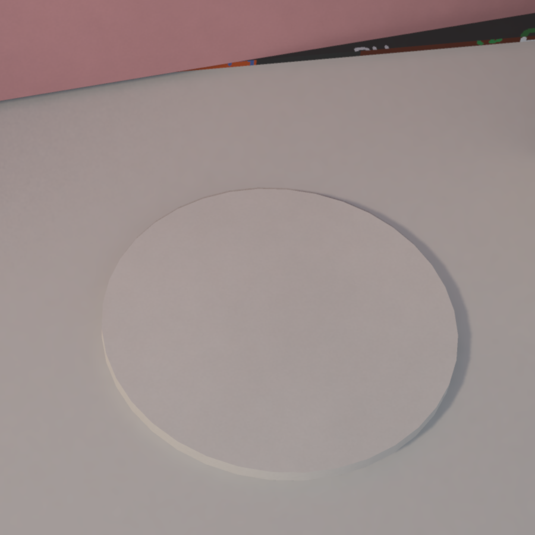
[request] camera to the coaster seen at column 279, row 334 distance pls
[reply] 402 mm.
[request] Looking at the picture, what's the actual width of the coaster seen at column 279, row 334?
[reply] 100 mm.
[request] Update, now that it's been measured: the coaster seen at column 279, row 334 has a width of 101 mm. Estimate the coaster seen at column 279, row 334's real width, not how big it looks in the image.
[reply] 101 mm.
